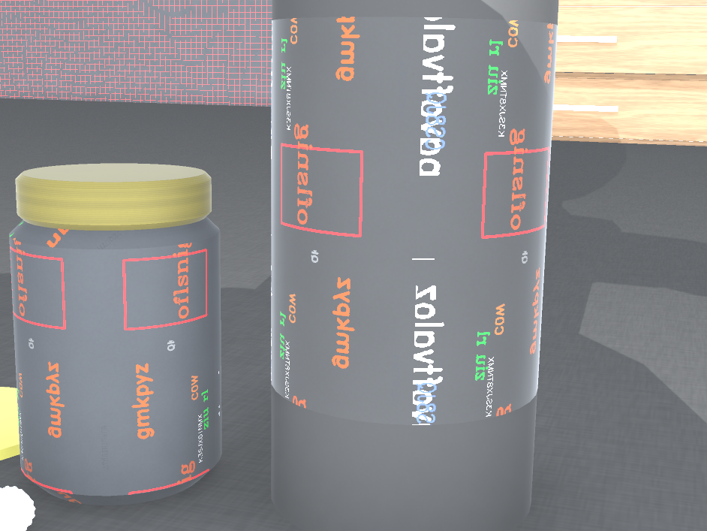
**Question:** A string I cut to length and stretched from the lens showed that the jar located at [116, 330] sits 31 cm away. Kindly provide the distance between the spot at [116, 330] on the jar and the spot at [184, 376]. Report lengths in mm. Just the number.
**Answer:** 28

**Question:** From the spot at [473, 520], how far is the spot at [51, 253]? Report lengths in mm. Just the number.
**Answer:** 151

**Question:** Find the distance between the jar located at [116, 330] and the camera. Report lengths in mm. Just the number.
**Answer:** 310

